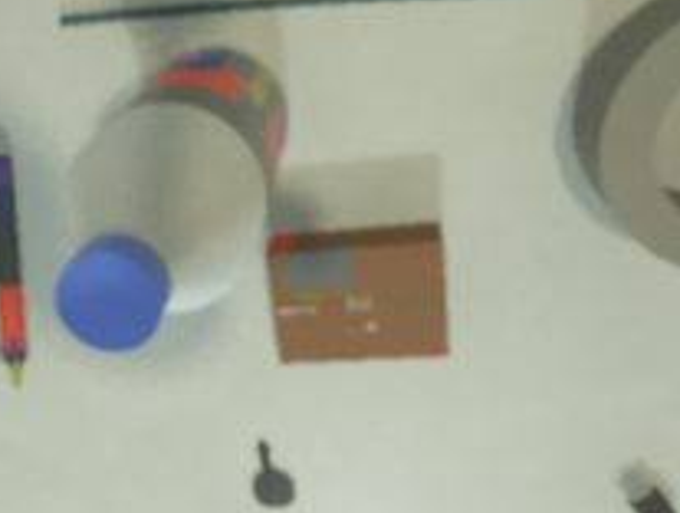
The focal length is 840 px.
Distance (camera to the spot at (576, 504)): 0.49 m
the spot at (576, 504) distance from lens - 0.49 m
